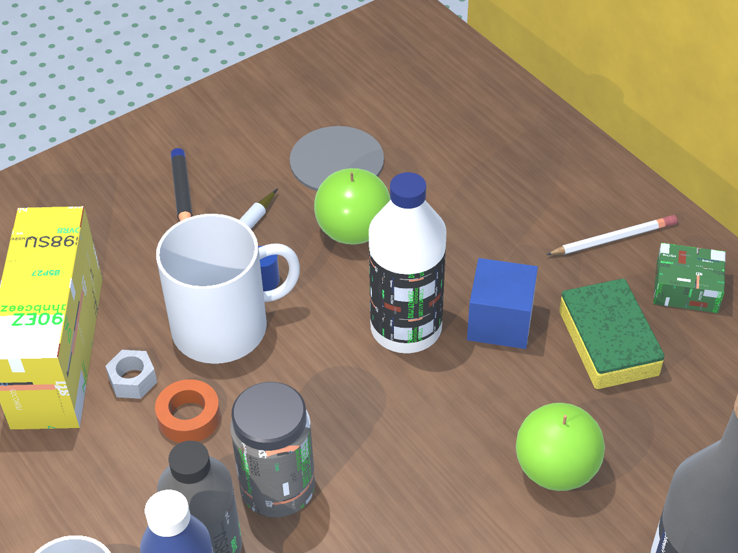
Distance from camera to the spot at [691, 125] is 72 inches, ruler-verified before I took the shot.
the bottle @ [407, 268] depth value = 56 inches
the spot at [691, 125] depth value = 72 inches
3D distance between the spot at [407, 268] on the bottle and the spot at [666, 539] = 17 inches
